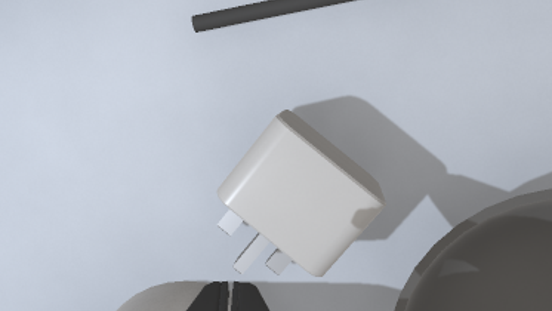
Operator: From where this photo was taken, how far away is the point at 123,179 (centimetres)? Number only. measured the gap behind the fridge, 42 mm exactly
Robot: 18.9
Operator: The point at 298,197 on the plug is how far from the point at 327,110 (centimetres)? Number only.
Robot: 4.4
